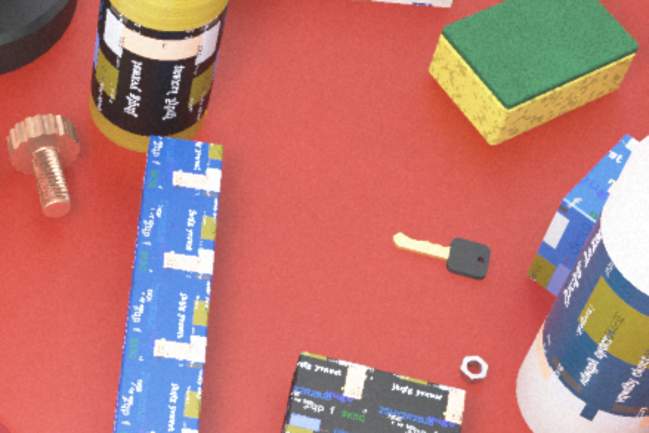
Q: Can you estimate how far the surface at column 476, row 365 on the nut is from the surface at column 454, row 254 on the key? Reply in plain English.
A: Going straight from the surface at column 454, row 254 on the key to the surface at column 476, row 365 on the nut covers 0.068 meters.
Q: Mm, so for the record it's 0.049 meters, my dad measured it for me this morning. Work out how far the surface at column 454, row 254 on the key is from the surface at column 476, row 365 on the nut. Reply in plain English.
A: Between the surface at column 454, row 254 on the key and the surface at column 476, row 365 on the nut, the distance is 0.049 meters.
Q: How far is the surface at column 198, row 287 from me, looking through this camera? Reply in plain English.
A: Seen from the camera, the surface at column 198, row 287 lies at a depth of 0.642 meters.
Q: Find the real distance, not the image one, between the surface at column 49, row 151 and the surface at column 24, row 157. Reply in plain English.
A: Between the surface at column 49, row 151 and the surface at column 24, row 157, the distance is 0.011 meters.
